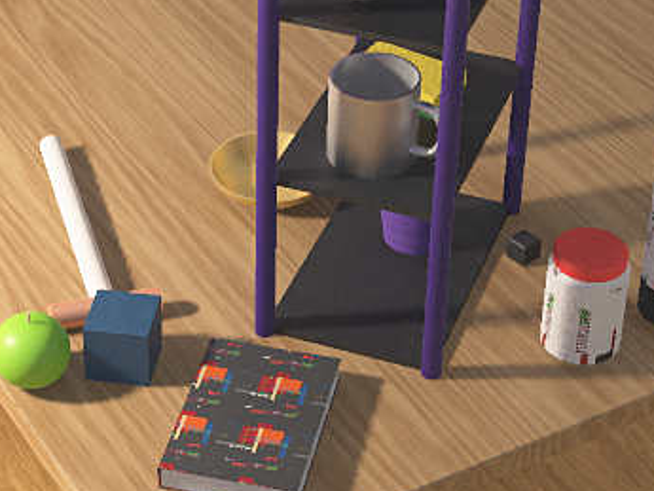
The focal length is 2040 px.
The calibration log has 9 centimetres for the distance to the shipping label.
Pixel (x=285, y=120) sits 231 centimetres from the camera.
